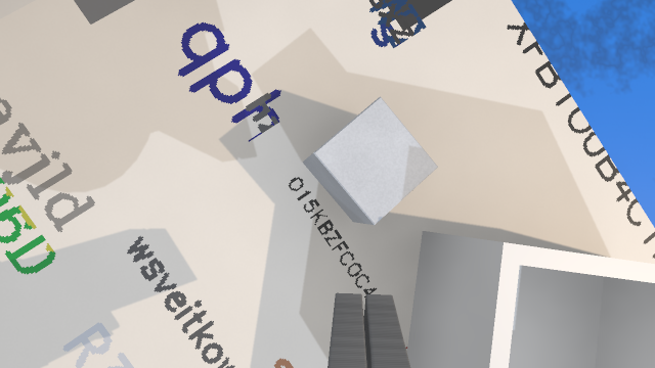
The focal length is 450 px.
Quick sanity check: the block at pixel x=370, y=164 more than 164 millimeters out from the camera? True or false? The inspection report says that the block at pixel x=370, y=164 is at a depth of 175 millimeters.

True.

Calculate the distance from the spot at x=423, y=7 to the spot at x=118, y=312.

201 millimeters.

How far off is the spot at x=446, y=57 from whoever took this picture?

223 millimeters.

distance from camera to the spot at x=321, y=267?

207 millimeters.

